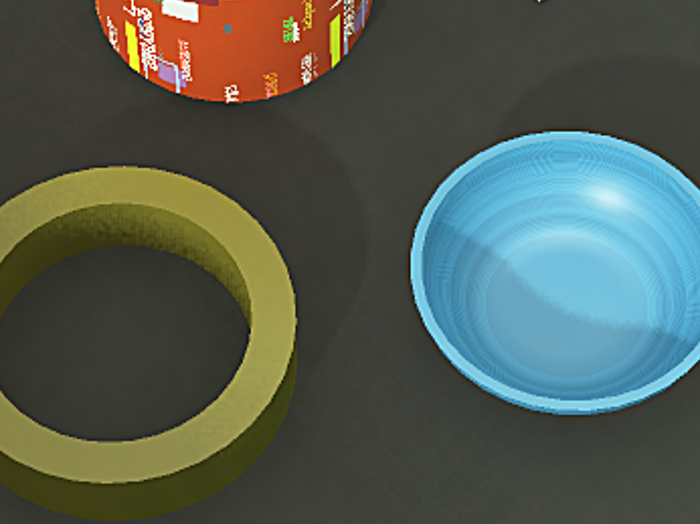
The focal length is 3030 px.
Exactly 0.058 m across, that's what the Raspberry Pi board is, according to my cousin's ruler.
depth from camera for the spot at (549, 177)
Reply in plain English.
The depth of the spot at (549, 177) is 0.879 m.
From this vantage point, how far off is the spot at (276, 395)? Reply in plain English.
The spot at (276, 395) is at a depth of 0.836 m.
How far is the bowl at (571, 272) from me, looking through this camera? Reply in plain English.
The camera depth at the bowl at (571, 272) is 0.875 m.
